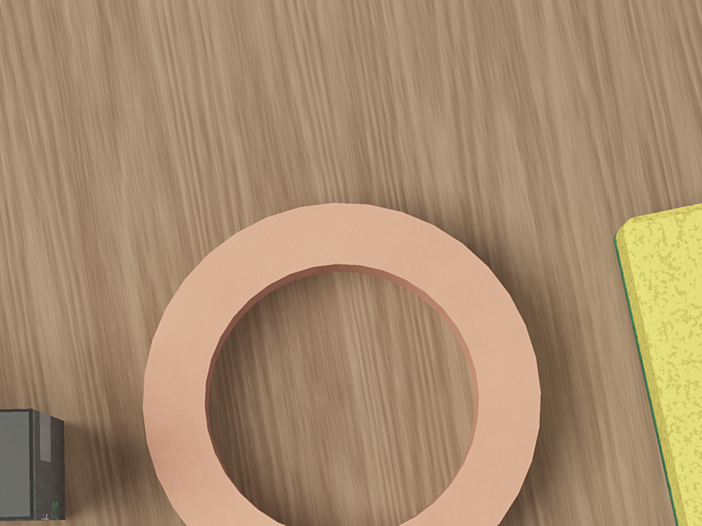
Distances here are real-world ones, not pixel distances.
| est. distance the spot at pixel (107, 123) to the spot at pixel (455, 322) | 11.8 centimeters |
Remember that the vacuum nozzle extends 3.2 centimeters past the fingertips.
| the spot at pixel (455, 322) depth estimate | 78.2 centimeters |
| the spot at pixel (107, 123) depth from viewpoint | 81.1 centimeters |
